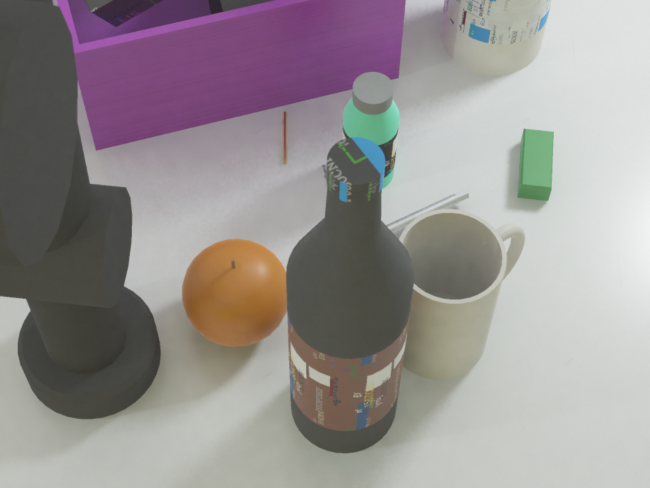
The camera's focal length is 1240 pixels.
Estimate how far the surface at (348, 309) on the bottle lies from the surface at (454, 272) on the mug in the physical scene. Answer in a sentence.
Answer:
Measured in 3D, the distance from the surface at (454, 272) on the mug to the surface at (348, 309) on the bottle is 217 millimeters.
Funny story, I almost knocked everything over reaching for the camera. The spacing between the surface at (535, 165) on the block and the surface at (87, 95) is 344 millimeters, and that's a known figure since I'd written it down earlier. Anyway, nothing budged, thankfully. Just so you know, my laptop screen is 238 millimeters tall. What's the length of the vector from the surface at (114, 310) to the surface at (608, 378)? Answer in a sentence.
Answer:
In the real scene, the surface at (114, 310) and the surface at (608, 378) are separated by 350 millimeters, point to point.
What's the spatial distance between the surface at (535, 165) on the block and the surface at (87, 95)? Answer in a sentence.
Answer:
Measured point to point, the surface at (535, 165) on the block and the surface at (87, 95) are 344 millimeters apart.
